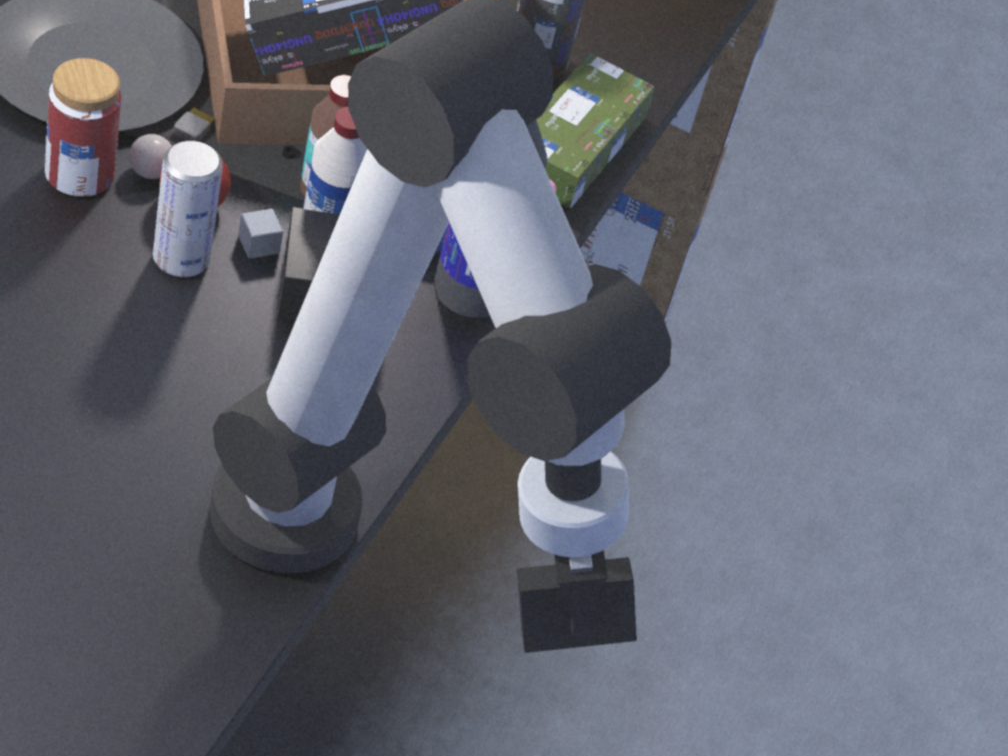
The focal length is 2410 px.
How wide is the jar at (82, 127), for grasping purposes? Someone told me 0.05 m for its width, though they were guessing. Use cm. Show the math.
Depth ≈ 224.8 cm
Edges: (47, 124), (118, 129)
Apparent size = √((118 - 47)² + (129 - 124)²) = 71 px
Physical size = depth · apparent size / focal length = 224.8 · 71 / 2410 = 6.6 cm
